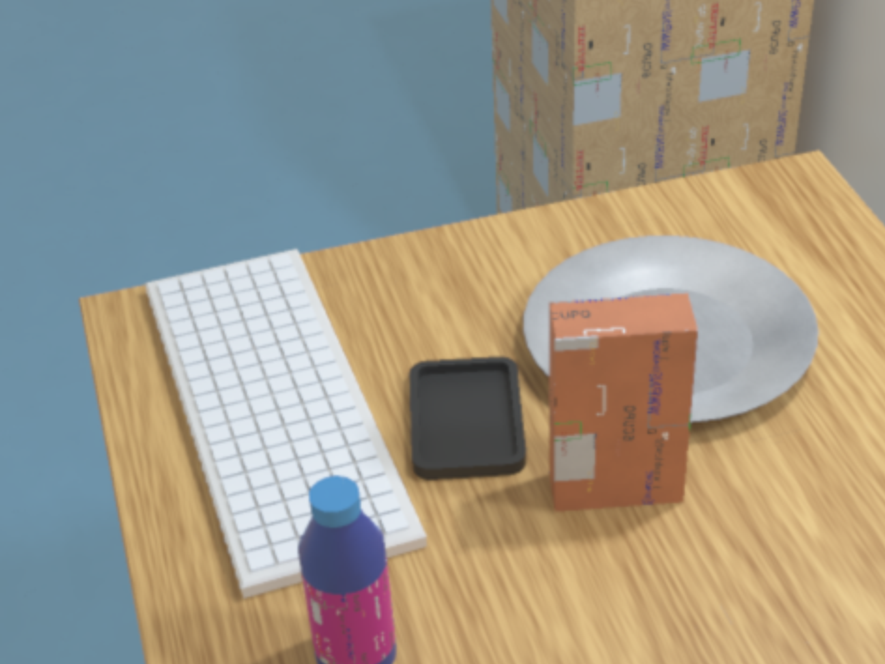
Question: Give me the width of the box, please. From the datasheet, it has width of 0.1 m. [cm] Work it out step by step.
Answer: Real size = 10.0 cm (as stated)
So the width is 10.0 cm.
